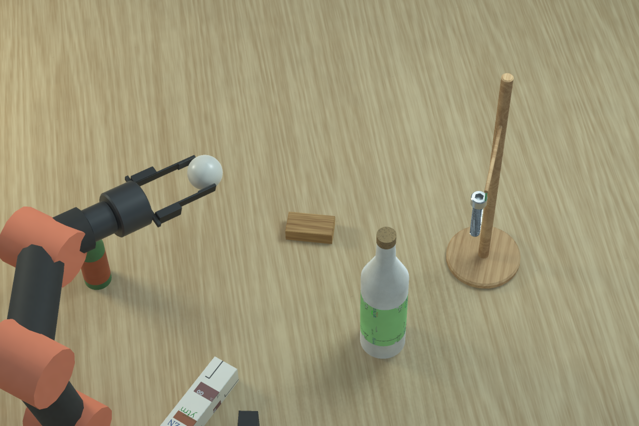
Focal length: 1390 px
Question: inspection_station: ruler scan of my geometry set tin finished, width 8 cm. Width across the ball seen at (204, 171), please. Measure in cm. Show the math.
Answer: Depth ≈ 220.3 cm
Opposite edges: (187, 175), (221, 168)
Span in pixels = √((221 − 187)² + (175 − 168)²) = 35 px
Real span = depth × span in pixels / focal length = 220.3 × 35 / 1390 = 5.5 cm
